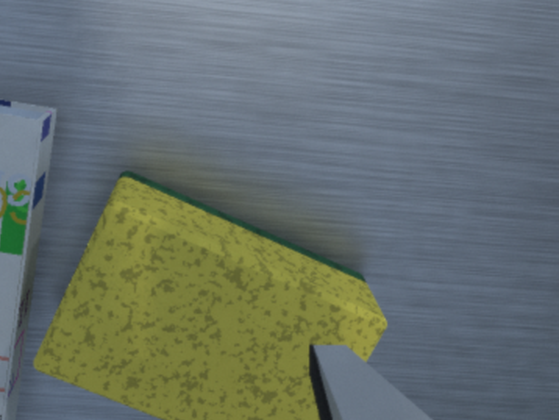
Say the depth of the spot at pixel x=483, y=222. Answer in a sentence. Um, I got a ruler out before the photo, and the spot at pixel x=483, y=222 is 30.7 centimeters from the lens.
The spot at pixel x=483, y=222 is at a depth of 30.7 centimeters.

